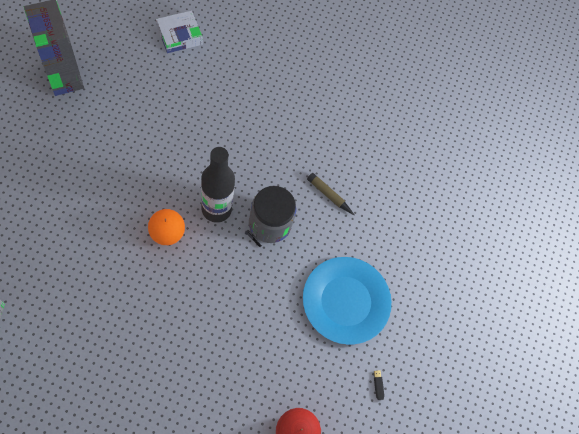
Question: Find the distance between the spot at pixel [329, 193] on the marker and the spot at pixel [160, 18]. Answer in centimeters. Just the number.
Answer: 52.9

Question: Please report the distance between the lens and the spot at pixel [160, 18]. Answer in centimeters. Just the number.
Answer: 142.5

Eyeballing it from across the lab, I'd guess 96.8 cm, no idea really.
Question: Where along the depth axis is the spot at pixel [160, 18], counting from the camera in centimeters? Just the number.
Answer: 142.5

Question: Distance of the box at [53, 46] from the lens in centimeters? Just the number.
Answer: 122.2

